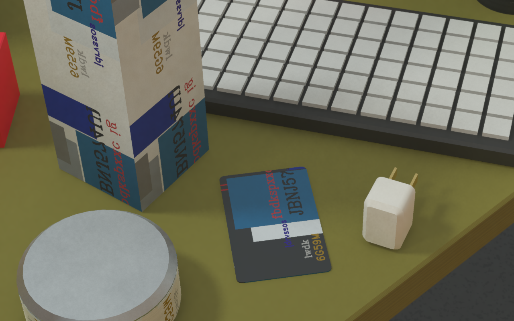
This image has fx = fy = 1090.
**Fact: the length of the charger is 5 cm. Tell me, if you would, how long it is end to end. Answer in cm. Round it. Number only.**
5

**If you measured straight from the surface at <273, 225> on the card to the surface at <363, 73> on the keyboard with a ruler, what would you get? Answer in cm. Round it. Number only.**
15

